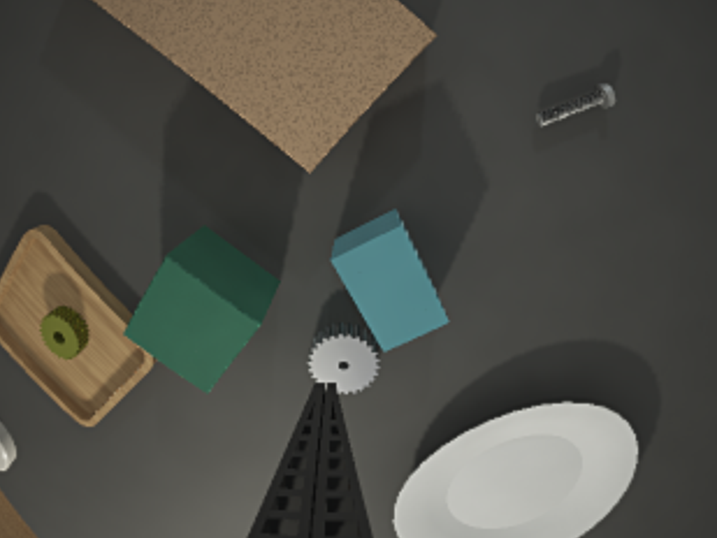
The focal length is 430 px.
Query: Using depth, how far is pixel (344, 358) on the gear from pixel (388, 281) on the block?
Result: about 7.1 centimeters
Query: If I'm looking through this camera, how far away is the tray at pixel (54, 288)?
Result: about 26.9 centimeters
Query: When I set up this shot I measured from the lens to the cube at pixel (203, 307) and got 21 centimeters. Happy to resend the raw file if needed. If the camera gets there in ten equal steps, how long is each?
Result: 2.1 centimeters
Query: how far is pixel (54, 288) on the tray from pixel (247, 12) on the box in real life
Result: about 24 centimeters
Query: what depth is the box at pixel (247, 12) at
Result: about 18 centimeters
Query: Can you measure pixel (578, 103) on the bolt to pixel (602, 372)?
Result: about 20.4 centimeters
